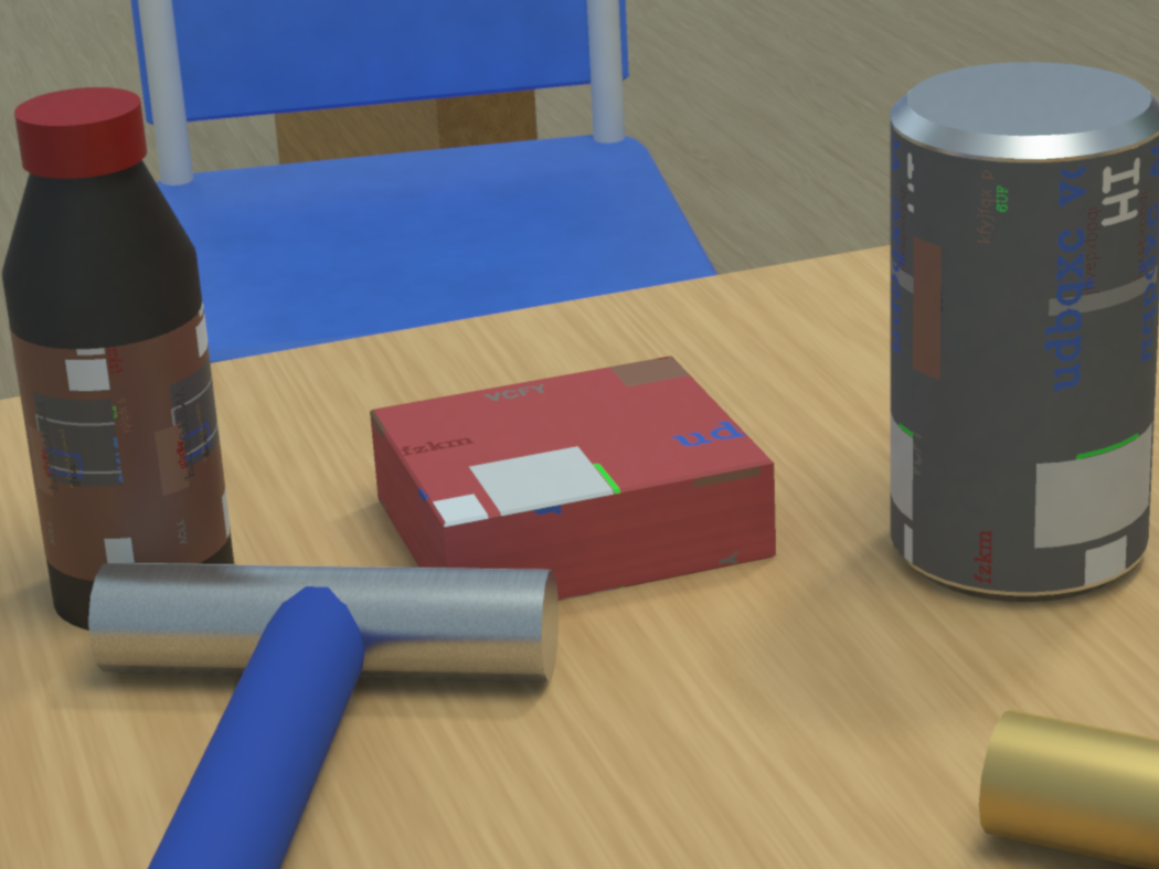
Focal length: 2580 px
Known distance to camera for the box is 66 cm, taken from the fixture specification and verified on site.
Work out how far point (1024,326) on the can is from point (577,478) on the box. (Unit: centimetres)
Approximately 12.3 centimeters

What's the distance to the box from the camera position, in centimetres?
66 centimeters

